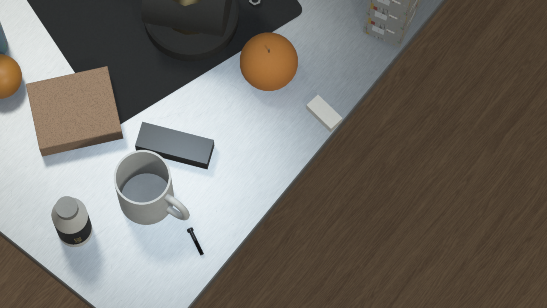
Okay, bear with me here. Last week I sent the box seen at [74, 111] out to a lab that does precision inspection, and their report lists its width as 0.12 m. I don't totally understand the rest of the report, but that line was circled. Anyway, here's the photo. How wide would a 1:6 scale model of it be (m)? 0.02 m
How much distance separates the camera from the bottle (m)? approximately 2.35 m
